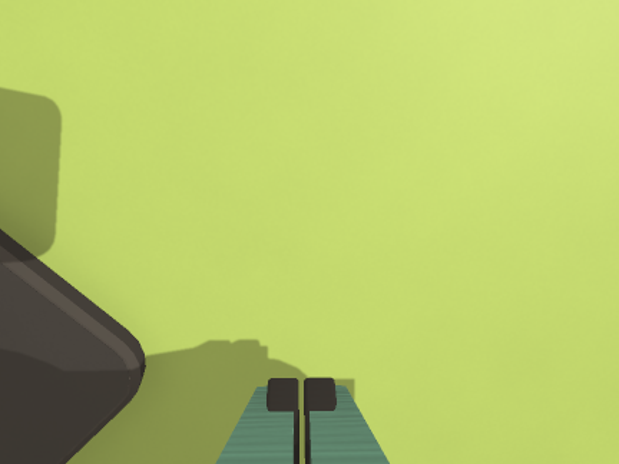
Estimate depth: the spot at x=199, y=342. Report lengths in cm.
About 13.8 centimetres from the camera.
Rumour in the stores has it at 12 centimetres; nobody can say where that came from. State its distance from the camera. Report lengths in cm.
I'd say 13.8 centimetres.
